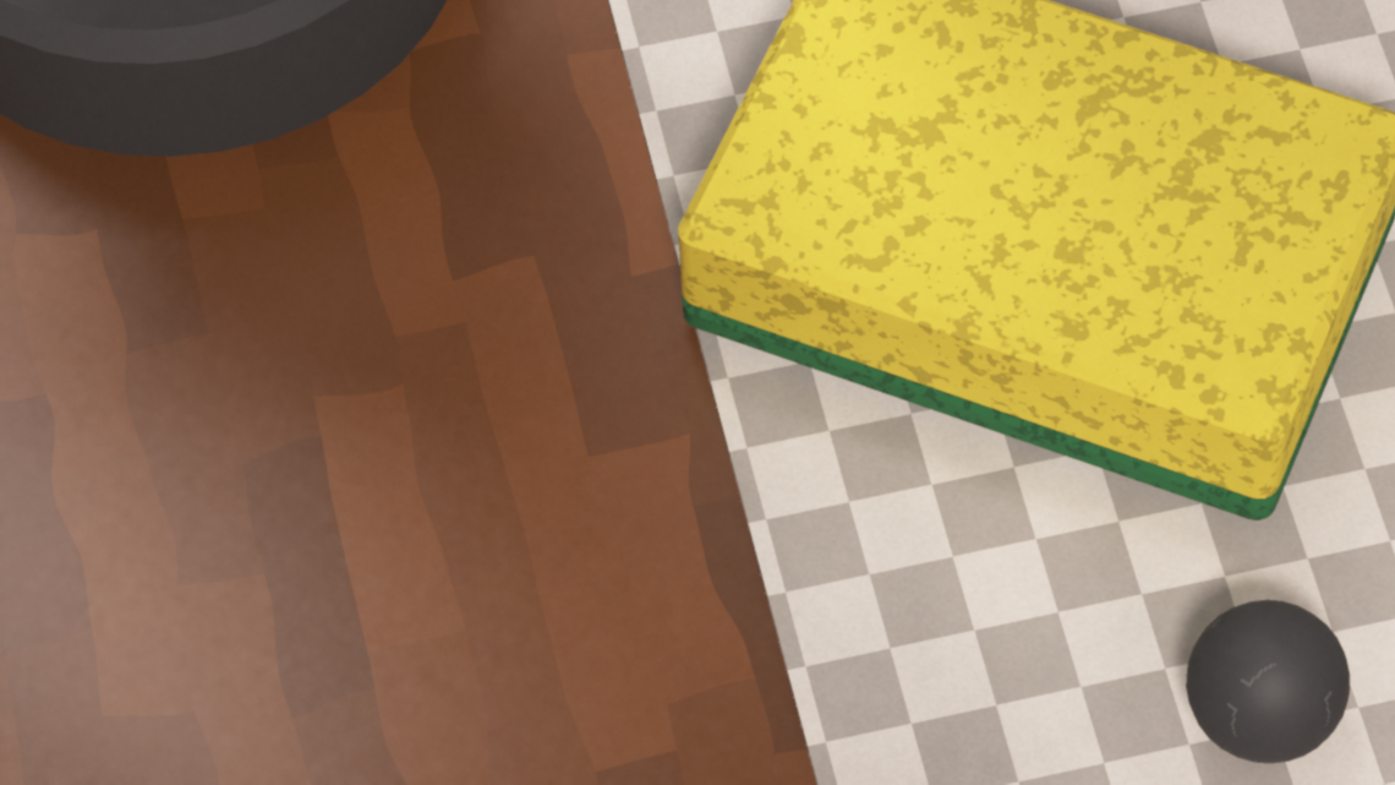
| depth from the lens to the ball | 0.7 metres |
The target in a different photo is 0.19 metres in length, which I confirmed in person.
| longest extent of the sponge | 0.11 metres |
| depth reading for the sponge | 0.74 metres |
